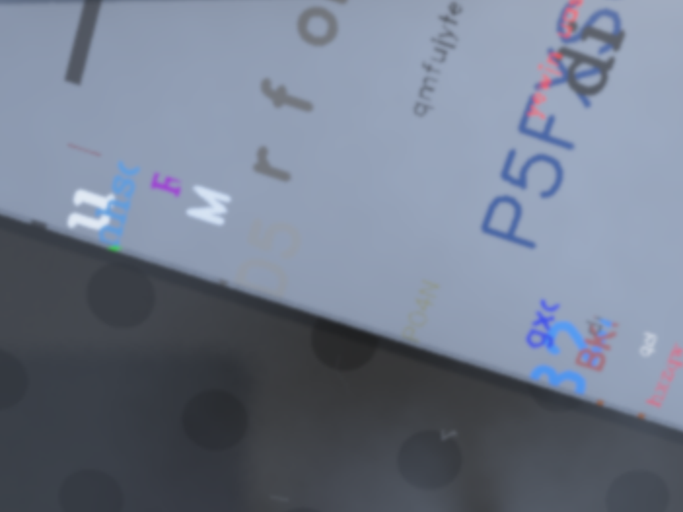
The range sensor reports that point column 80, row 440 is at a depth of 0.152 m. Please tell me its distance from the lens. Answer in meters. 0.152
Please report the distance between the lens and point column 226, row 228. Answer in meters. 0.129
